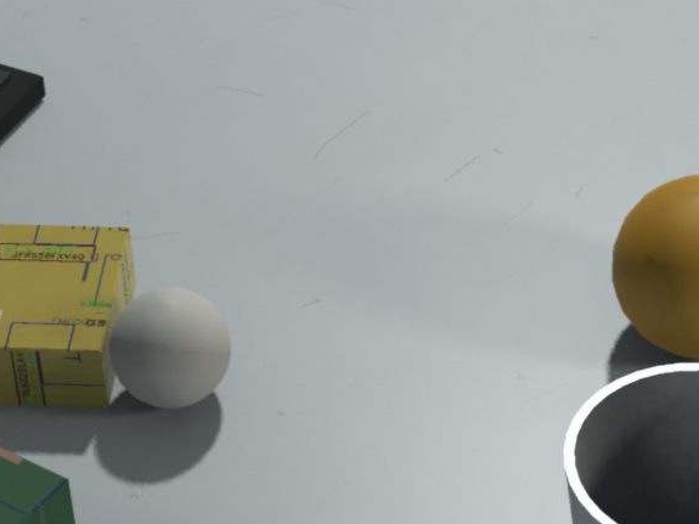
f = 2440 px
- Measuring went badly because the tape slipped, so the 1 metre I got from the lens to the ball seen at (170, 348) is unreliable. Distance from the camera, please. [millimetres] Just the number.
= 895
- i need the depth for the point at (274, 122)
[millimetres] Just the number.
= 1061
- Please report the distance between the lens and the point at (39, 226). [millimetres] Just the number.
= 964
